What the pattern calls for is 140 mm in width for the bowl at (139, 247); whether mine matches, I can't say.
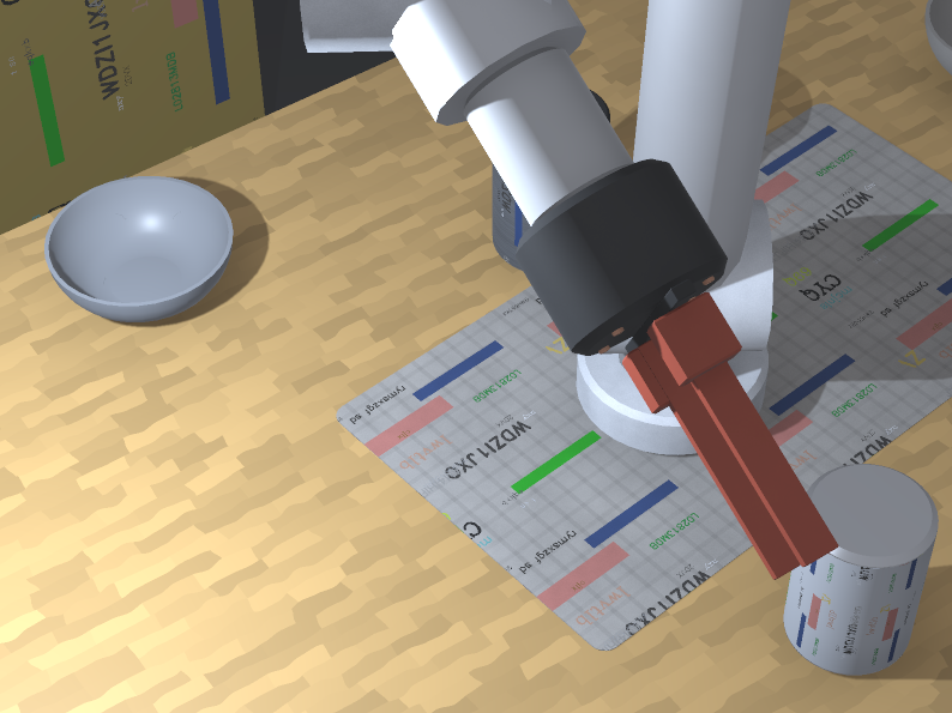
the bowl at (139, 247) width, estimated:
126 mm
